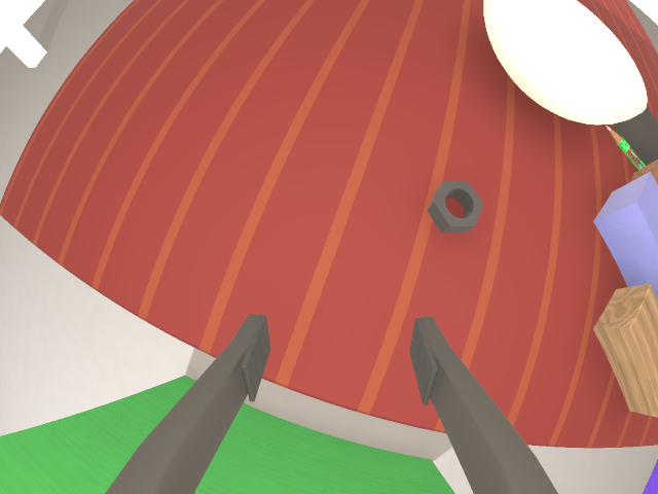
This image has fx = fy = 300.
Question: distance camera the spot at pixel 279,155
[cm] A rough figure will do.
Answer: 17 centimetres

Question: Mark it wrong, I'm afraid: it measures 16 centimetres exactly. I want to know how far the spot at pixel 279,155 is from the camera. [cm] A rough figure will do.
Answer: 16 centimetres

